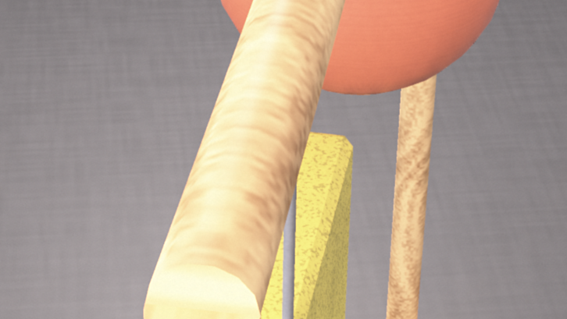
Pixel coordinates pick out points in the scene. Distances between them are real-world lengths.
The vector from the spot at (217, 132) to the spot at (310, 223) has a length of 10.2 cm.
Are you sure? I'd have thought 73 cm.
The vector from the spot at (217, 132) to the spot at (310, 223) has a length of 10.2 cm.
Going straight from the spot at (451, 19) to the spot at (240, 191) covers 15.2 cm.
